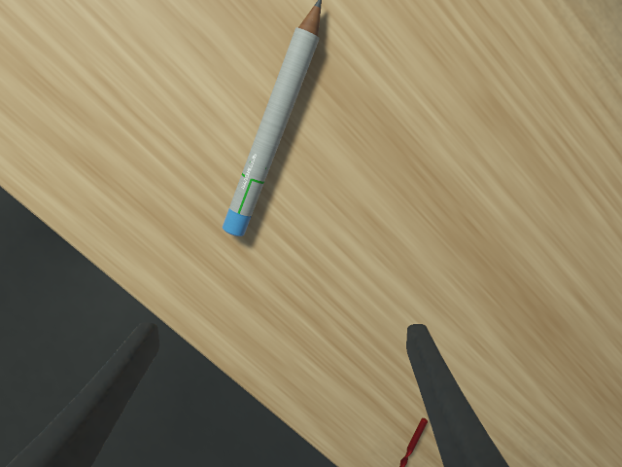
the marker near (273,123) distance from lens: 28.3 cm
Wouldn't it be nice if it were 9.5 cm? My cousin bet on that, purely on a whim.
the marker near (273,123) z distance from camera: 28.3 cm
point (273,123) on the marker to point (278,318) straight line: 13.5 cm
